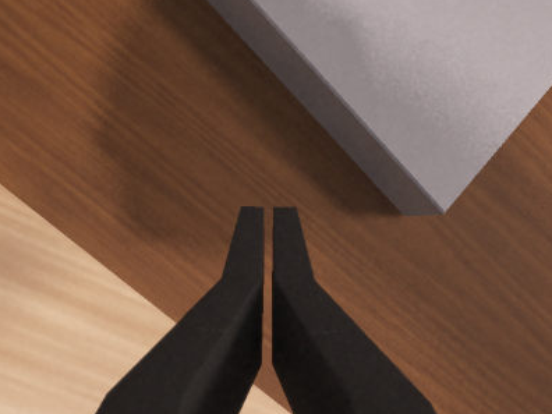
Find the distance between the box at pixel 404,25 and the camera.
16.3 cm
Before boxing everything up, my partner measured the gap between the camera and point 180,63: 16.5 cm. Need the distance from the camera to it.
16.5 cm
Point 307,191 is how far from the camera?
17.7 cm
